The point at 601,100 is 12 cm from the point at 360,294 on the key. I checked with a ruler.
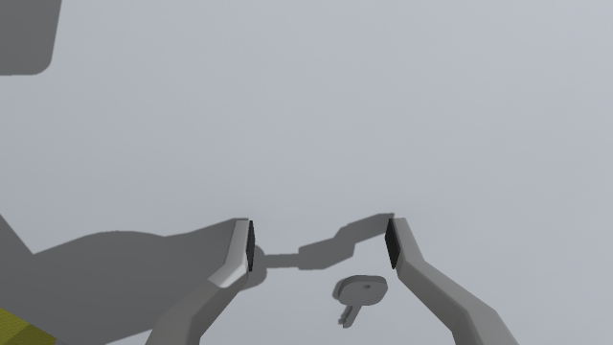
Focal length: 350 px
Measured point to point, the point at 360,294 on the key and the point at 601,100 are 12 cm apart.
